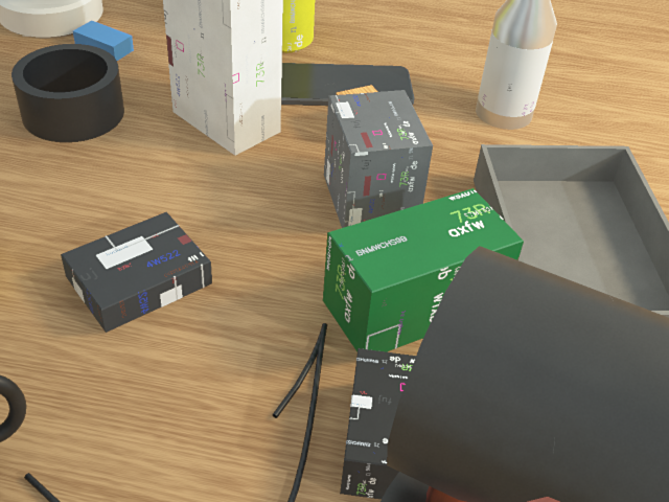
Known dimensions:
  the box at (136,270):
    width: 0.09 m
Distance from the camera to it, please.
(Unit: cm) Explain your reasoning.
Actual size ≈ 9.0 cm (given)
Endpoints: (79, 295), (193, 242)
Size in pixels = √((193 - 79)² + (295 - 242)²) = 126 px
Focal length ≈ 830 px
Depth = focal length × actual size / size in pixels = 830 × 9.0 / 126 = 59.3 cm
